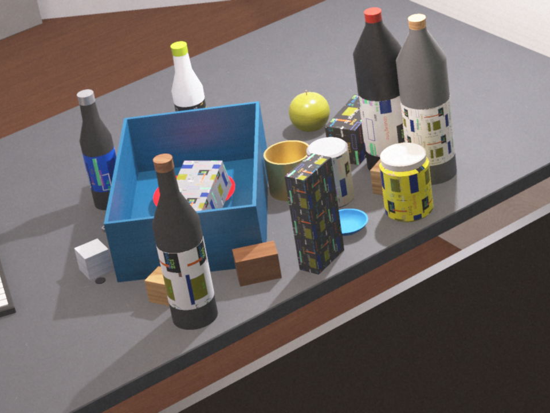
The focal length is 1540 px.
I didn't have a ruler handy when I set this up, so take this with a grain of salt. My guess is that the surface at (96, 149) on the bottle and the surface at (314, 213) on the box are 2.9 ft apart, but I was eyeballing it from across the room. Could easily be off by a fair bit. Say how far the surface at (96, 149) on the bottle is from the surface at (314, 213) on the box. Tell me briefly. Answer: 1.6 ft
